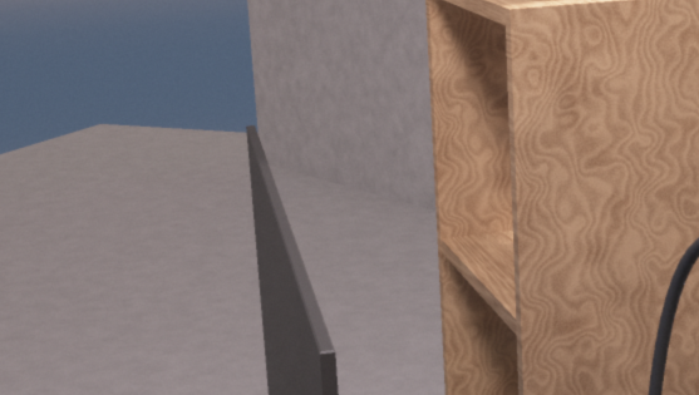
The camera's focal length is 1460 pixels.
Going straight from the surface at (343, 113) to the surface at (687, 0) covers 4.72 meters.
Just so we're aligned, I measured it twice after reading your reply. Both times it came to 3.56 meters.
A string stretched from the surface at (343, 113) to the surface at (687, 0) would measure 3.56 meters.
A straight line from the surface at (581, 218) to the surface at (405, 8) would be 3.21 meters long.
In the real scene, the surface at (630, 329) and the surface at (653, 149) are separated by 0.12 meters, point to point.
